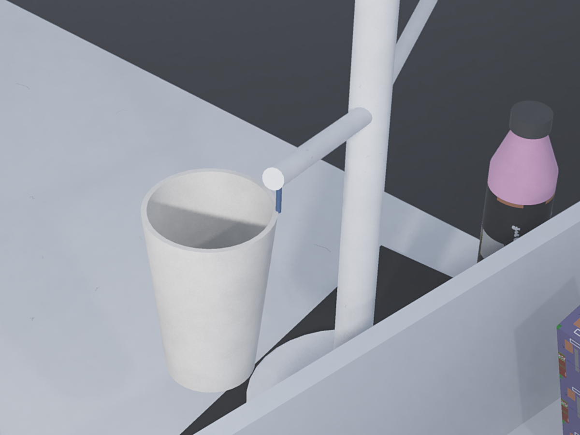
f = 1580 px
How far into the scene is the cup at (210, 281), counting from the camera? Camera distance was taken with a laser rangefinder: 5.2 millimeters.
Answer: That 5.2 millimeters doesn't fit this picture. I'd estimate 836 millimeters.
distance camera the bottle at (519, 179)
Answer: 1136 millimeters.
